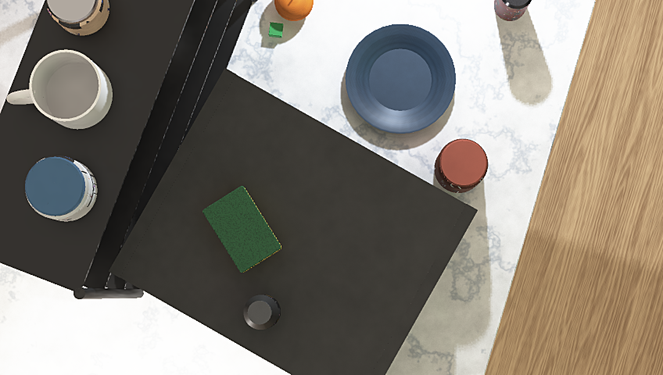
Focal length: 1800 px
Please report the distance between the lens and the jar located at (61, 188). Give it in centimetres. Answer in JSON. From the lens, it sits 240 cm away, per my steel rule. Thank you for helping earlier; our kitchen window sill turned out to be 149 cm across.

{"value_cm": 240}

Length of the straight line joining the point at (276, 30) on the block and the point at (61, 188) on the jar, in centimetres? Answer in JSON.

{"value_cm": 90}

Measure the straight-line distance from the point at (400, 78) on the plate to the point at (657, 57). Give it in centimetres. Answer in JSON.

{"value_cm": 101}

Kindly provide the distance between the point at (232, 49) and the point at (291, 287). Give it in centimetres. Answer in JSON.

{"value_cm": 72}

